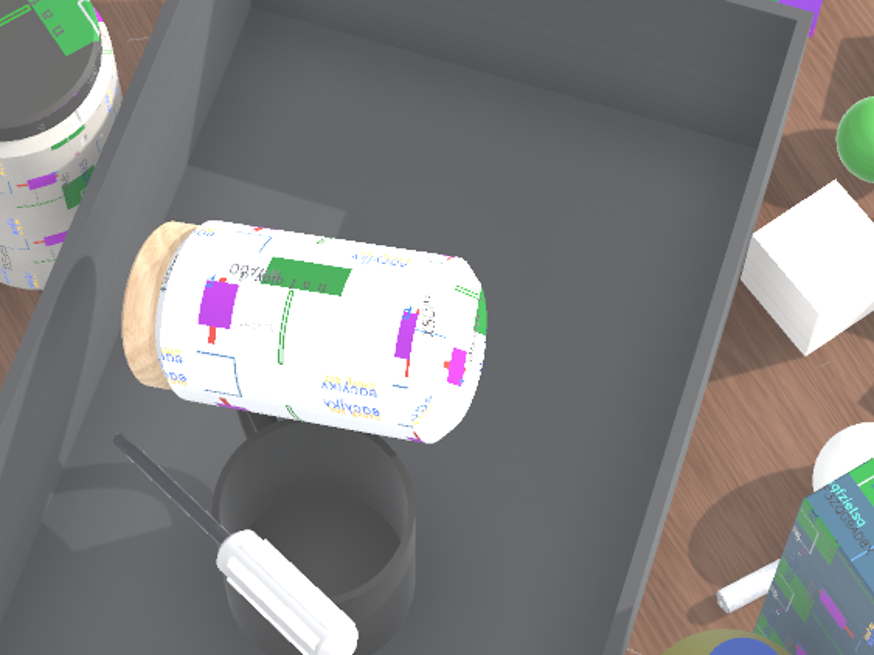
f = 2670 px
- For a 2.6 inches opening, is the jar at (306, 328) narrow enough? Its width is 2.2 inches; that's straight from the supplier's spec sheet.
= yes
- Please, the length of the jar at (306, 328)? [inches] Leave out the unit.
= 4.3
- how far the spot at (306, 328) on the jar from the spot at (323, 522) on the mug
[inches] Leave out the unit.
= 4.5
